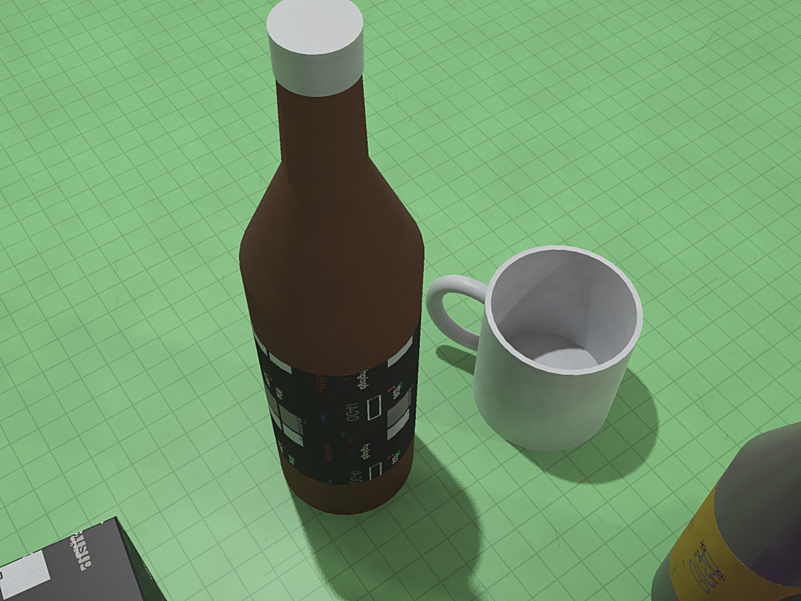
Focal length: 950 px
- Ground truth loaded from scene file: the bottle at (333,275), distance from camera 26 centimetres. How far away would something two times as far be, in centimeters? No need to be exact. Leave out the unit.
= 52
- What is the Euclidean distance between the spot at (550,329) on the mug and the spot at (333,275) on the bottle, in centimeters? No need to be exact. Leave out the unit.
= 19
